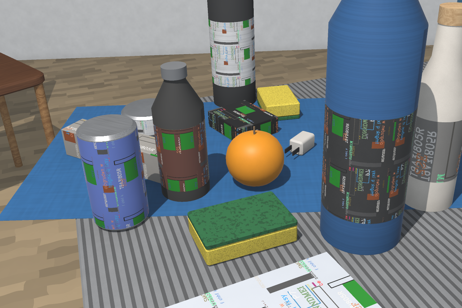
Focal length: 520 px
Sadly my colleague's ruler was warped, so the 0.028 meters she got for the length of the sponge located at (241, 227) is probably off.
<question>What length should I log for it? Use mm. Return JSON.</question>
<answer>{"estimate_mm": 109}</answer>
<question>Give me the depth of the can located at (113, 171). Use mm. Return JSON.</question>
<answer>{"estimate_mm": 564}</answer>
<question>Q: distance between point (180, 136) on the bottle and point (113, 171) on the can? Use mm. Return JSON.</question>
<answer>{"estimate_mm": 91}</answer>
